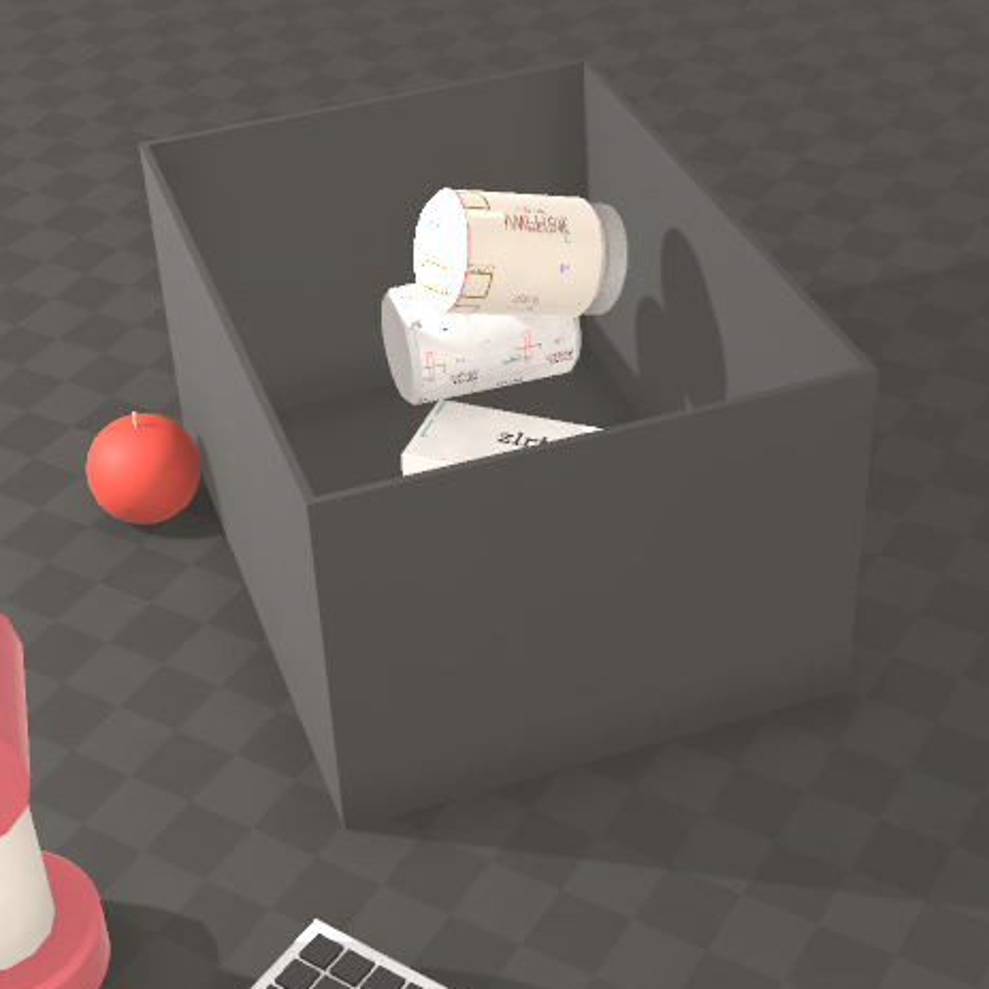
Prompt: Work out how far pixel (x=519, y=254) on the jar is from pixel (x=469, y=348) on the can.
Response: ~3.5 in

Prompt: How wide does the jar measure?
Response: My estimate is 2.7 in.

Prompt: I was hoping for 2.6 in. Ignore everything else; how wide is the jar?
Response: It's about 2.7 in across.

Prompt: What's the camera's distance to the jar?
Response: It's 45.5 in away.

